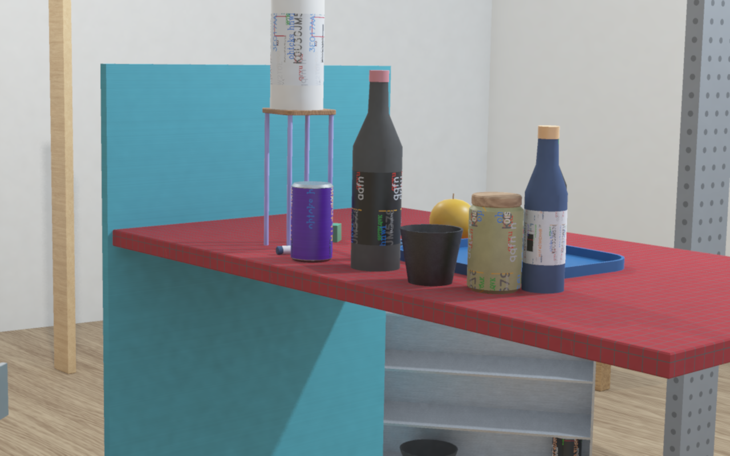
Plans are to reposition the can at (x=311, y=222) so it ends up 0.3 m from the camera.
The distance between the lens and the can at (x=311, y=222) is 2 m.
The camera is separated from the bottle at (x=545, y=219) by 1.8 m.
